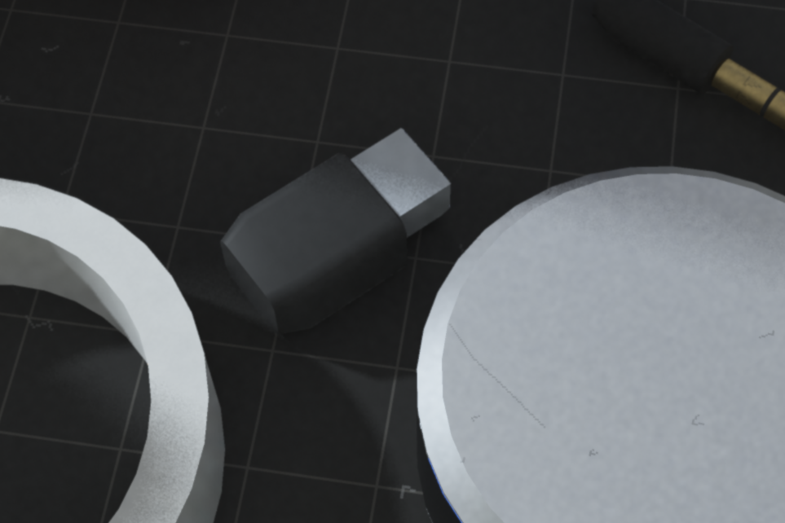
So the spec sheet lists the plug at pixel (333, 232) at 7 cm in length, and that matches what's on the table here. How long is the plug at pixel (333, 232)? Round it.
Based on your figure, 7 cm.

